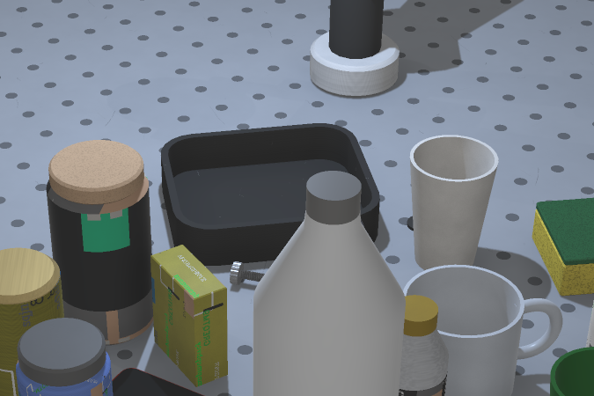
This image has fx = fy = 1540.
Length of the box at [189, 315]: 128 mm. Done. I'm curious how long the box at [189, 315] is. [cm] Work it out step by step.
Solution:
Actual span = 12.8 cm (your figure)
Answer: 12.8 cm
